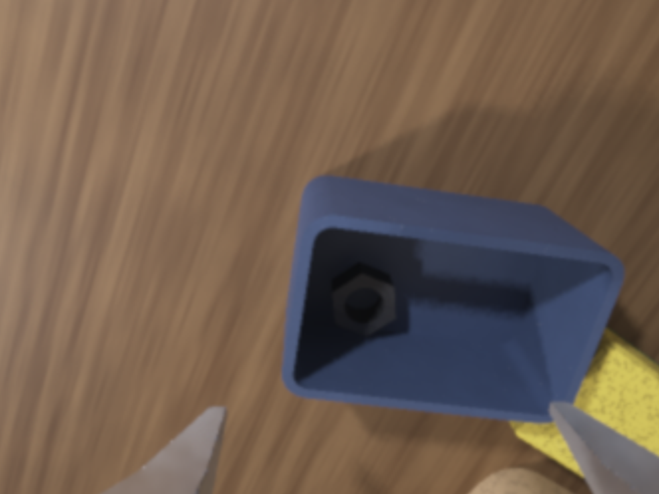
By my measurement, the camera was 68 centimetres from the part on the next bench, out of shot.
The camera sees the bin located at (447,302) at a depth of 24.4 centimetres.
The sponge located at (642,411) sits 22.7 centimetres from the camera.
